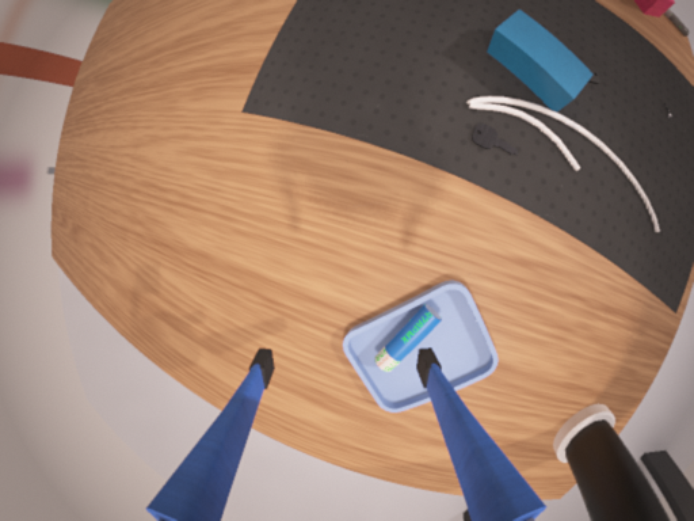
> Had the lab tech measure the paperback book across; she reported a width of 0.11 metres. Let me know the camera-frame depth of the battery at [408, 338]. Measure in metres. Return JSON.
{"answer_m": 0.223}
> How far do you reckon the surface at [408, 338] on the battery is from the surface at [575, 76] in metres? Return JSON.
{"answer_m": 0.279}
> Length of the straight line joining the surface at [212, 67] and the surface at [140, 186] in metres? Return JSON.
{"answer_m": 0.203}
